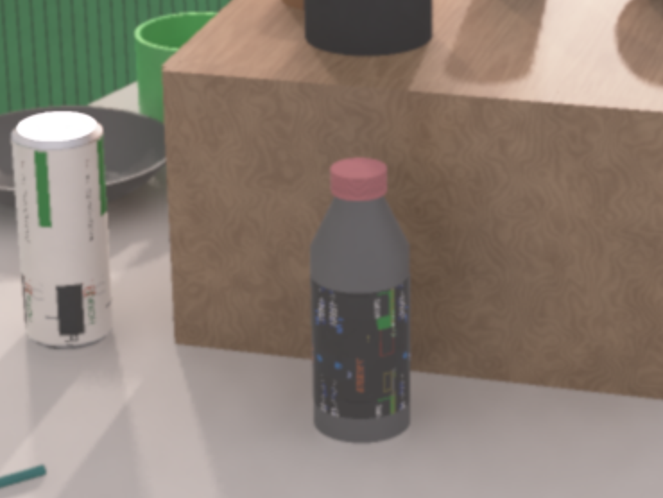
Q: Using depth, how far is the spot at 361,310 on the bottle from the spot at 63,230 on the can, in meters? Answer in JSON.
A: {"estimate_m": 0.21}
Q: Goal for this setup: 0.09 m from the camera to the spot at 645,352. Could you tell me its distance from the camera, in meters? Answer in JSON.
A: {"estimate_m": 1.38}
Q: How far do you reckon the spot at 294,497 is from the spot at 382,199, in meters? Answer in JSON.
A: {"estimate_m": 0.17}
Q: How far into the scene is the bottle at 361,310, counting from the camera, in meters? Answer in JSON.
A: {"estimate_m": 1.32}
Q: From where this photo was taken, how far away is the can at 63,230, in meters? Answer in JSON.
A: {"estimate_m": 1.43}
